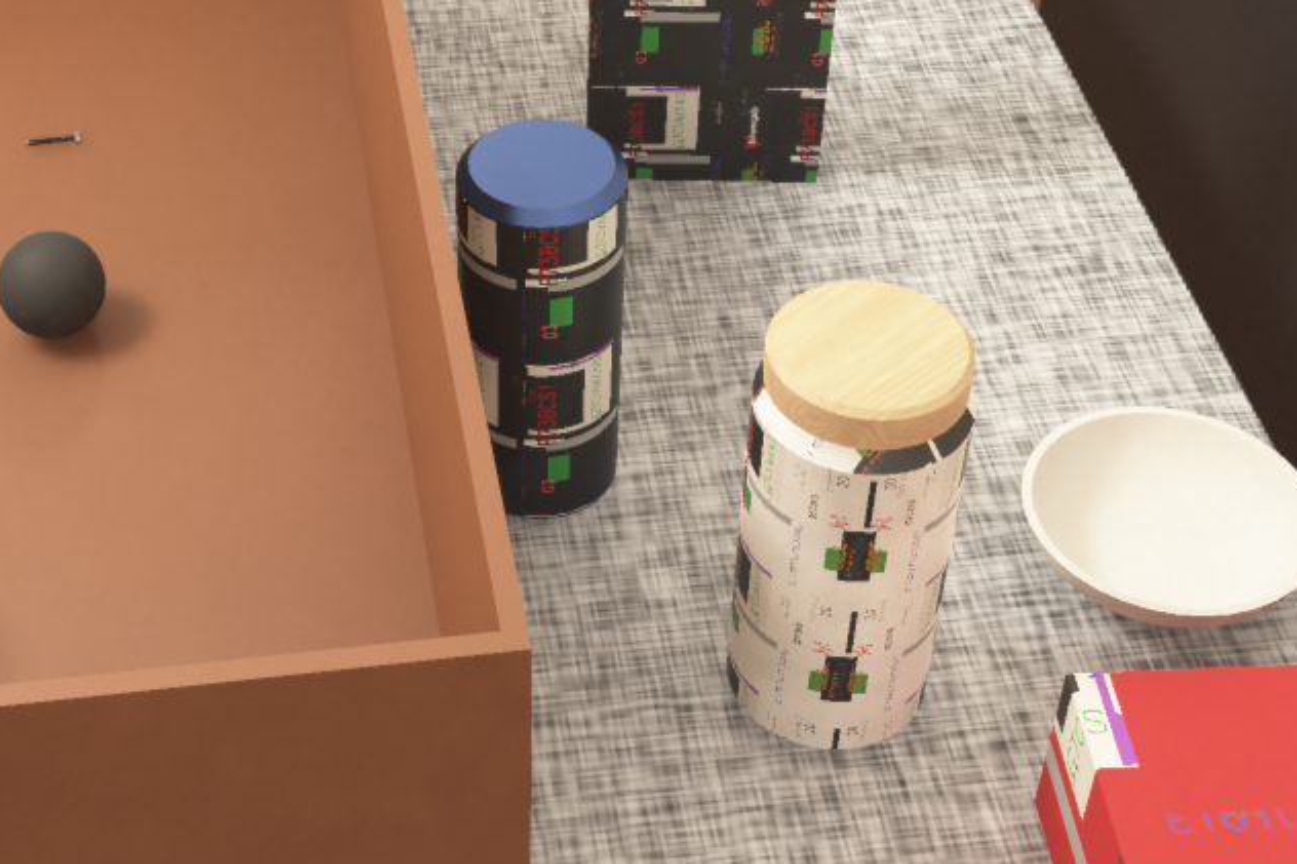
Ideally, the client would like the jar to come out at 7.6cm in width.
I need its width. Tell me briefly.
It's about 5.8cm across.
